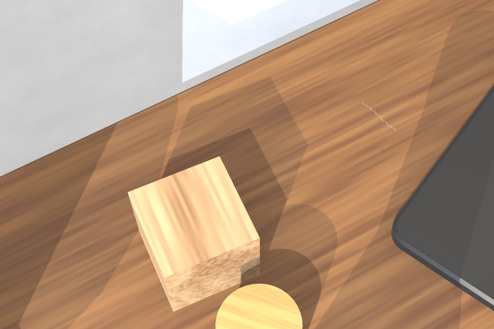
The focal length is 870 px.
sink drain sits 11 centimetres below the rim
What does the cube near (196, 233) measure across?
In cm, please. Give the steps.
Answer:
Distance ≈ 34.7 cm
Opposite edges: (148, 252), (246, 211)
Apparent size = √((246 − 148)² + (252 − 211)²) = 106 px
Actual size = distance × apparent size / focal length = 34.7 × 106 / 870 = 4.2 cm
